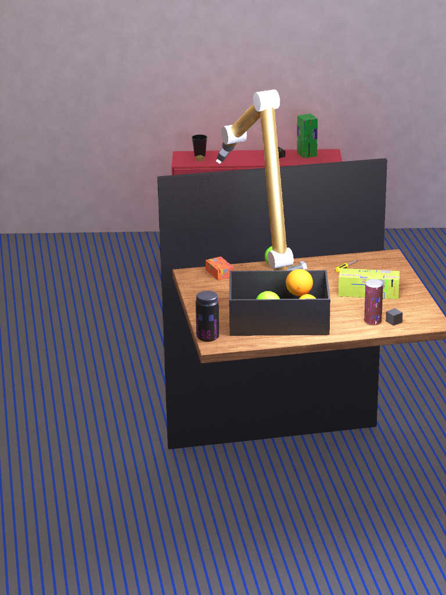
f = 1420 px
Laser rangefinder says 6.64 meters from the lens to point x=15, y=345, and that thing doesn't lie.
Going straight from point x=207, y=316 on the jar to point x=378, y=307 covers 0.58 meters.
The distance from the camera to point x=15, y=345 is 6.64 meters.
